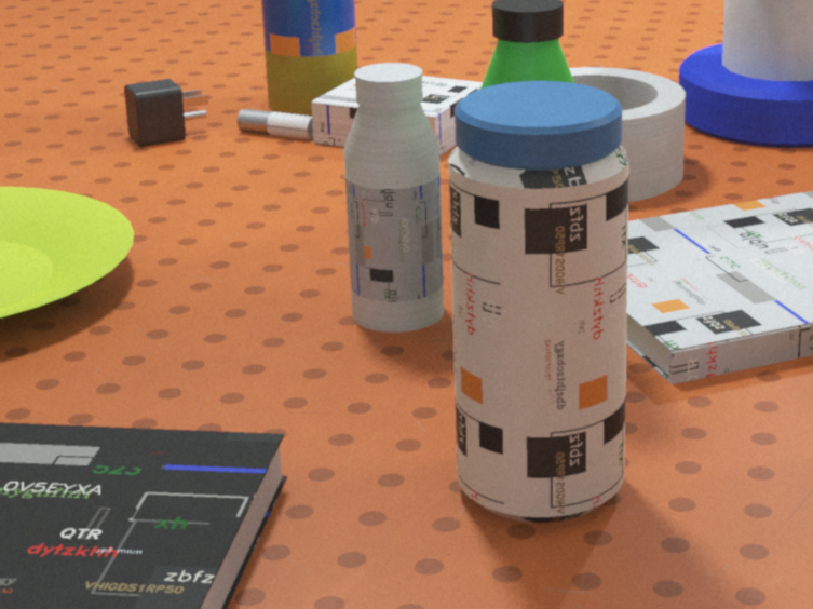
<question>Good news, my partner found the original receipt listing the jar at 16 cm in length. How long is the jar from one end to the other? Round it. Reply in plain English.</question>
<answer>Along its longest axis, the jar measures 16 cm.</answer>
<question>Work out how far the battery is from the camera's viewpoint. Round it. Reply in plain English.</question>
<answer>The battery sits 103 cm from the camera.</answer>
